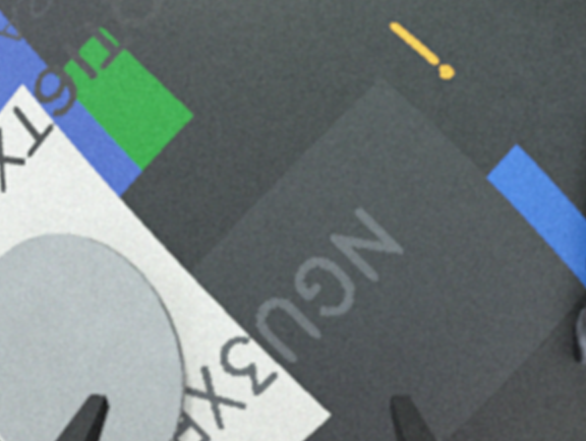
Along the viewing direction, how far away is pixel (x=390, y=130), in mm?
158
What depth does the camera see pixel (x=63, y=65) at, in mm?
174
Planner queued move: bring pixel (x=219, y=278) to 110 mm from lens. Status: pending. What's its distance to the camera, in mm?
161
